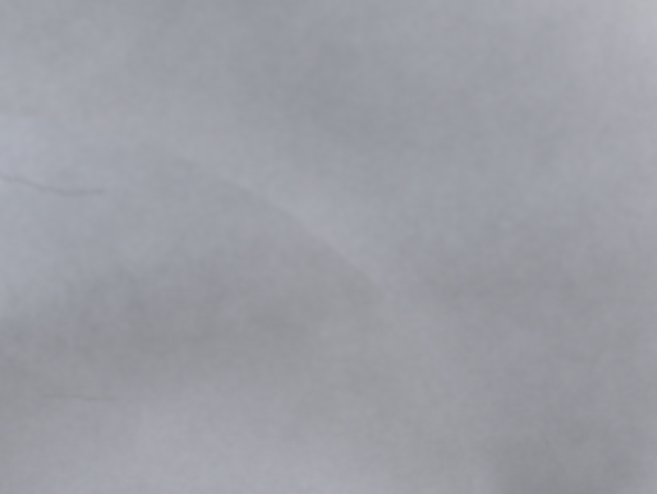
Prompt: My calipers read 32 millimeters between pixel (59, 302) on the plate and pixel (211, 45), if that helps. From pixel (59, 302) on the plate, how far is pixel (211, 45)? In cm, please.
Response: 3.2 cm

